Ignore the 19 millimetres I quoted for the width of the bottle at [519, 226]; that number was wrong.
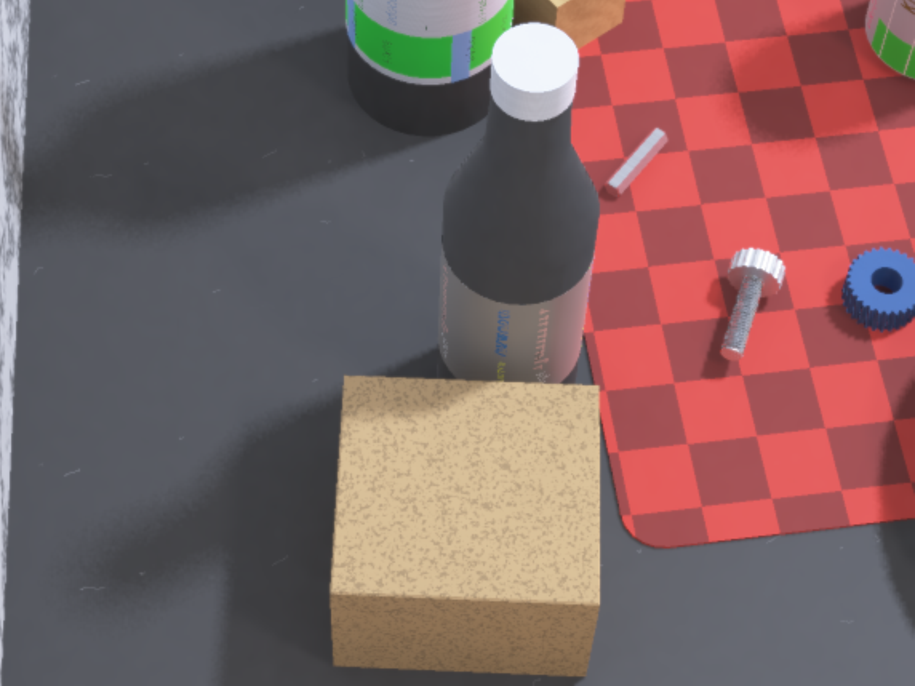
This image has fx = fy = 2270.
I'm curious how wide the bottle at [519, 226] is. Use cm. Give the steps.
Depth ≈ 85.7 cm
Edge pixels: (443, 199), (598, 206)
Size in pixels = √((598 − 443)² + (206 − 199)²) = 155 px
Real size = depth × size in pixels / focal length = 85.7 × 155 / 2270 = 5.9 cm
